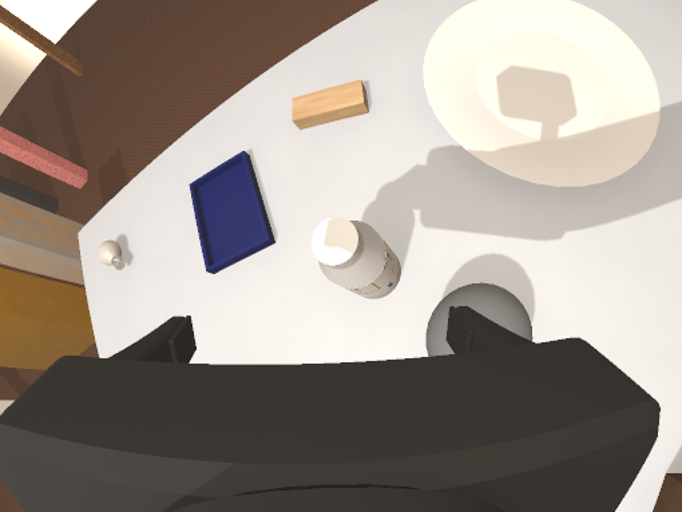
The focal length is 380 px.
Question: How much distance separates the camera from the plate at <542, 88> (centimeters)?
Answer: 30.1 cm

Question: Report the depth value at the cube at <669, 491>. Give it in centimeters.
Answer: 18.1 cm

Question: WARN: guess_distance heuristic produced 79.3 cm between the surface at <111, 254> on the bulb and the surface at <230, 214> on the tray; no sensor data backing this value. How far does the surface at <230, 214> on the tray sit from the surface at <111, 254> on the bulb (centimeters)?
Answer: 17.1 cm

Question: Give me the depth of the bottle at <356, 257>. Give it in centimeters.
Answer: 23 cm

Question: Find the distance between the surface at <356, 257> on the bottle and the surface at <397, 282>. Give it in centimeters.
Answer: 9.1 cm

